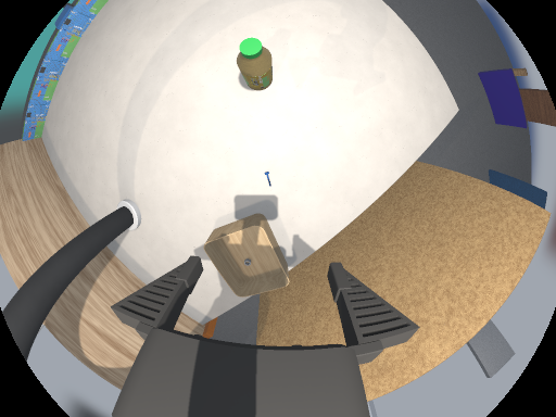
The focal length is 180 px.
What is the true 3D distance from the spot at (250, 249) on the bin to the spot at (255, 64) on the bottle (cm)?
38.8

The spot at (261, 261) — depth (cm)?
45.5

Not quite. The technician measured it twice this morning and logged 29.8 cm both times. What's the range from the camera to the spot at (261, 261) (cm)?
29.8

